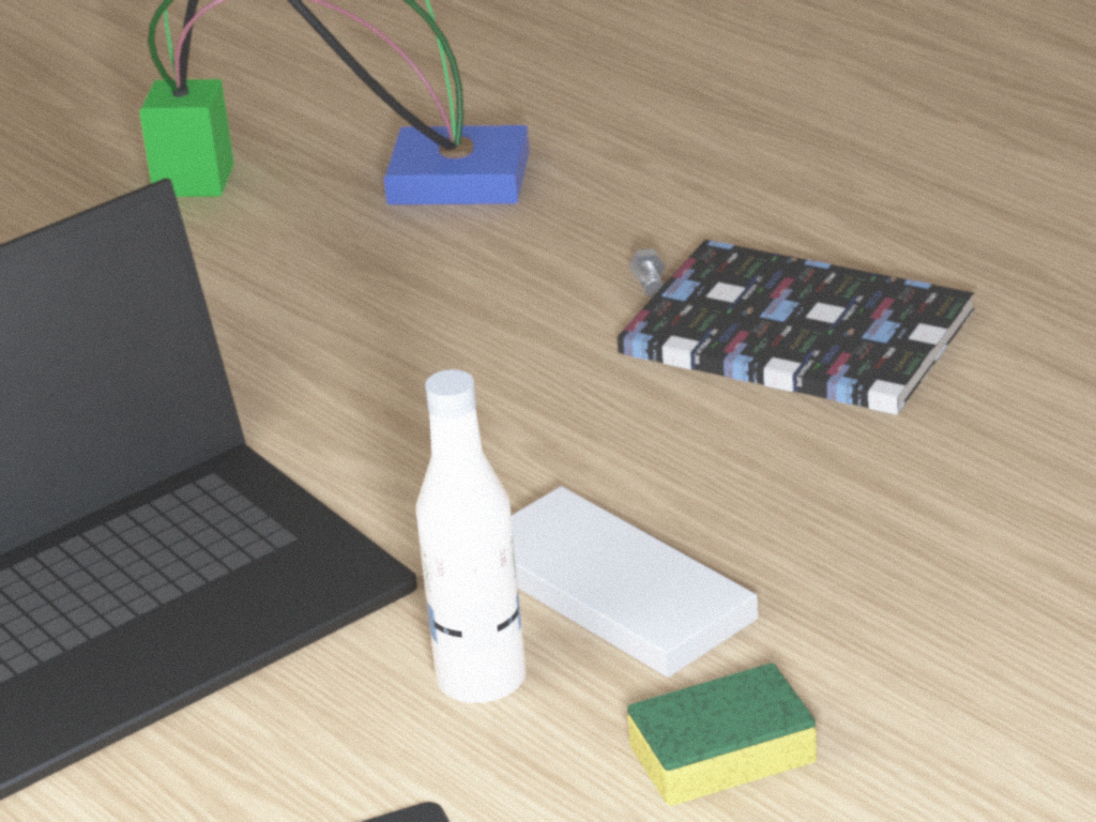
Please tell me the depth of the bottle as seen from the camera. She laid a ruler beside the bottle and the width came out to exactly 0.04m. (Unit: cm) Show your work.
Real size = 4.0 cm (as stated)
Edges: (419, 541), (512, 530)
Size in the image = √((512 - 419)² + (541 - 530)²) = 94 px
Focal length ≈ 2970 px
Depth = focal length · real size / size in the image = 2970 · 4.0 / 94 = 126.4 cm
